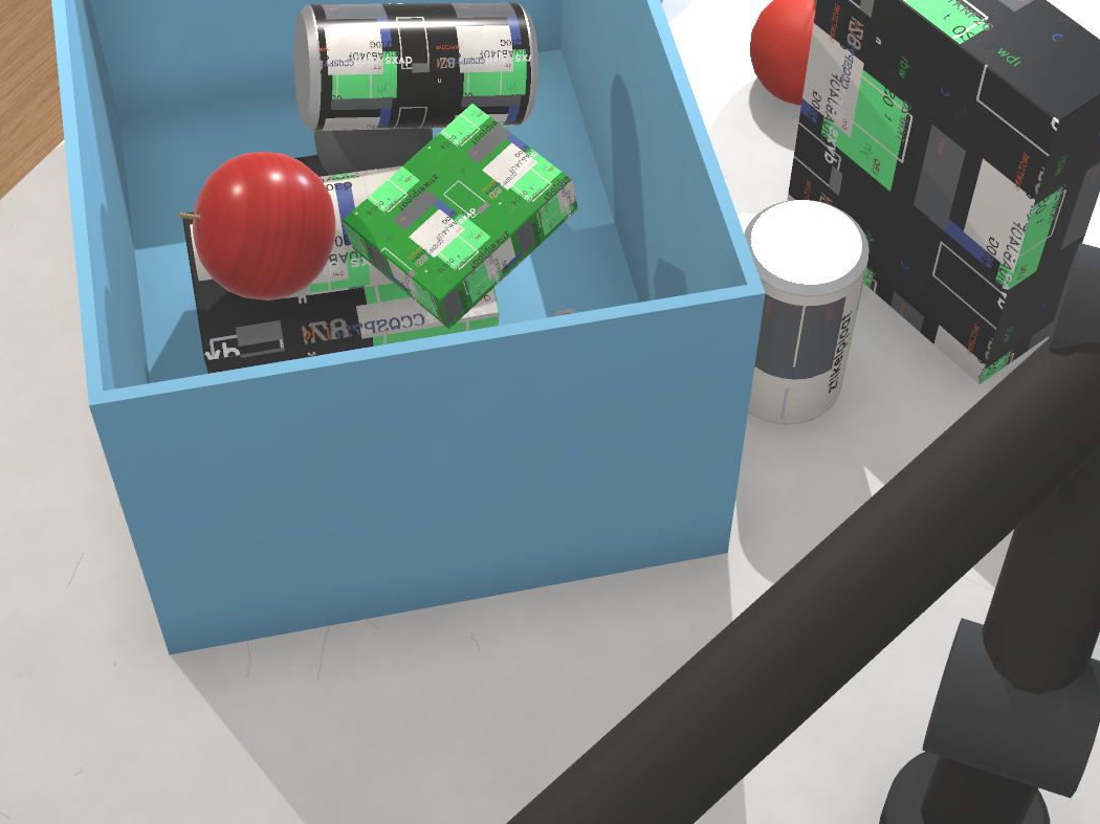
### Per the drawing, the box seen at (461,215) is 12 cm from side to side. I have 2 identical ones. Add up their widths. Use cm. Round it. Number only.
24

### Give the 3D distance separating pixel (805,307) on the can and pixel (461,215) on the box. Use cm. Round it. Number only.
23

